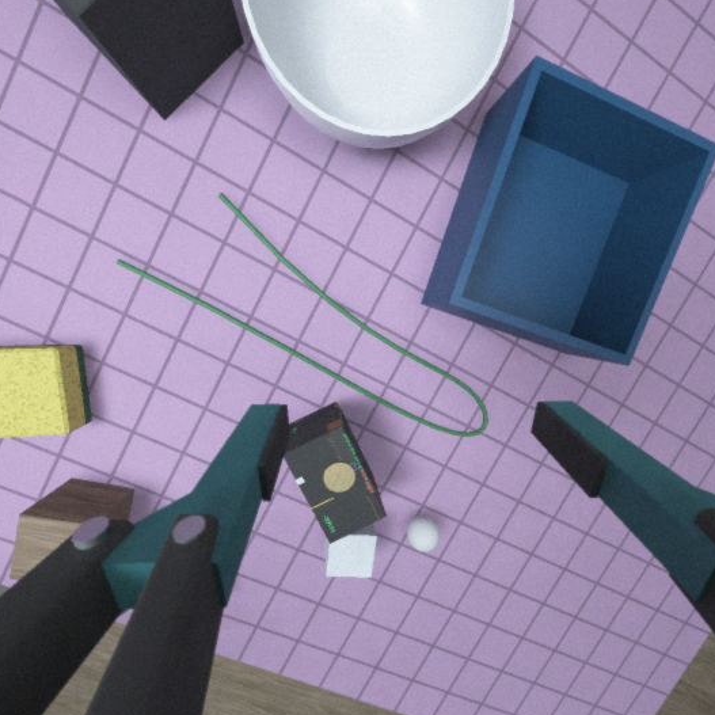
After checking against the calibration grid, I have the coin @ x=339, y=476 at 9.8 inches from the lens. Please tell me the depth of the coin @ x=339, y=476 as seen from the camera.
9.8 inches.
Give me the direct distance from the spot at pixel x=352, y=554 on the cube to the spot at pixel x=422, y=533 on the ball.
~2.8 inches.
